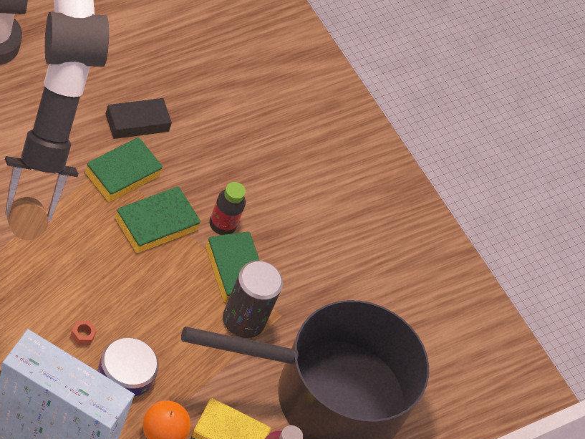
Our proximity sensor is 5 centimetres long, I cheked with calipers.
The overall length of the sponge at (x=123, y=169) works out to 11 centimetres.
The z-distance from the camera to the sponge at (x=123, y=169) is 325 centimetres.
